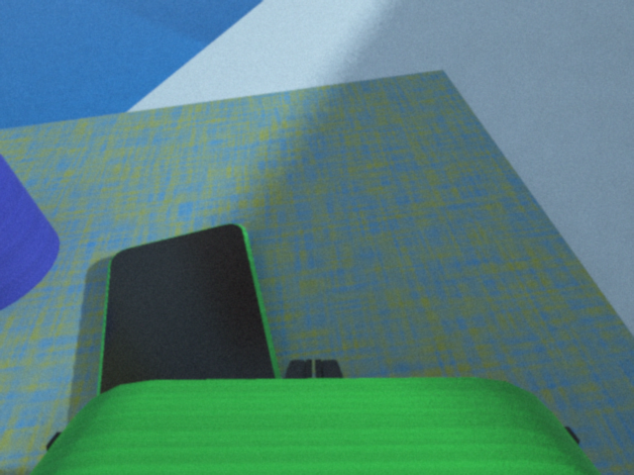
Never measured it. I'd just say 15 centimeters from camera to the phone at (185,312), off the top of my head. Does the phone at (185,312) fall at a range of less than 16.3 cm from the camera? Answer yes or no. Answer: no
